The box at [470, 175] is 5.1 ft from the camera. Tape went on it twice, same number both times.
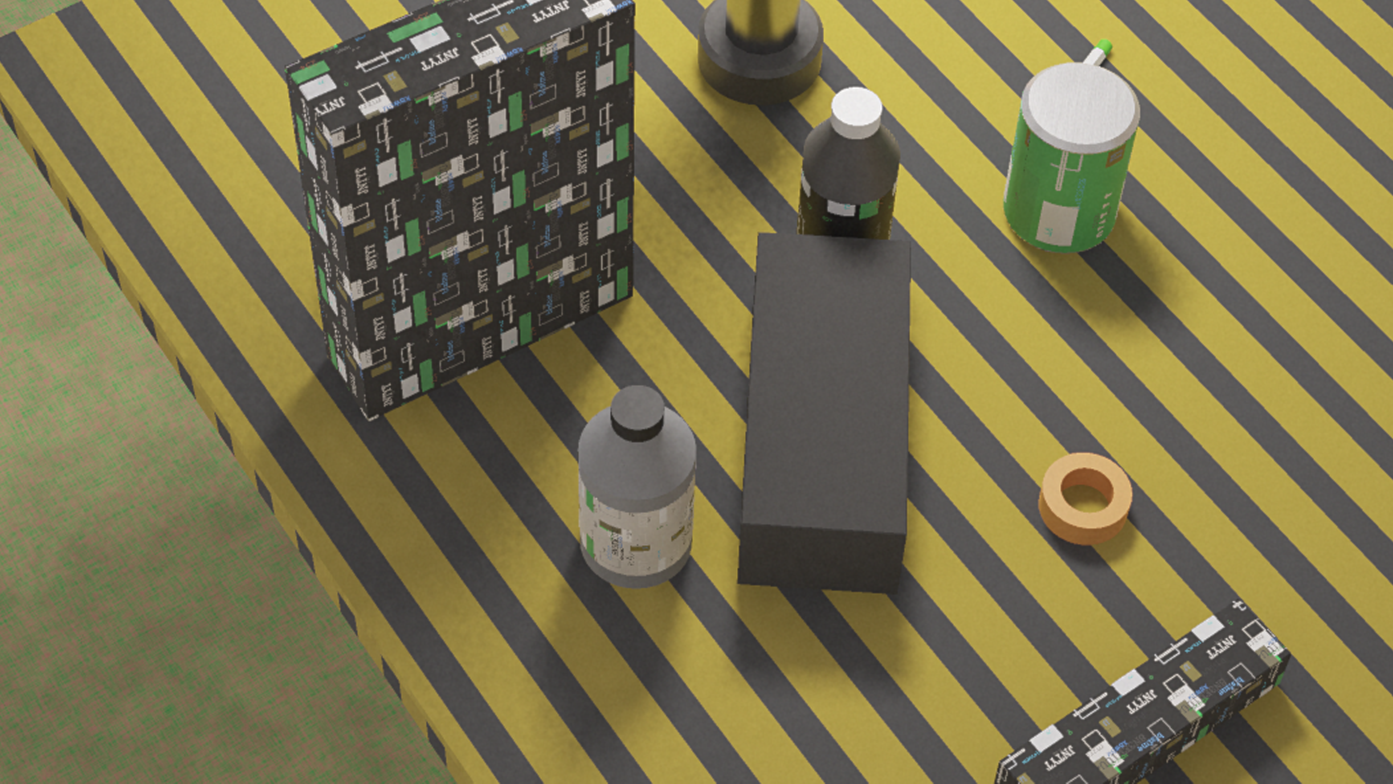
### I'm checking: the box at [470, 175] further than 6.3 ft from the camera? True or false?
False

